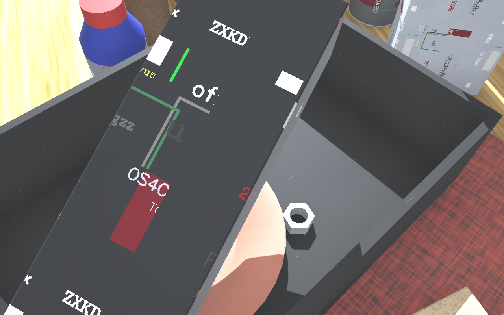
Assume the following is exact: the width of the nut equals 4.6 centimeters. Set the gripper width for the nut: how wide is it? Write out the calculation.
Physical size = 4.6 cm (as stated)
No estimate is needed, so the answer is 4.6 cm.
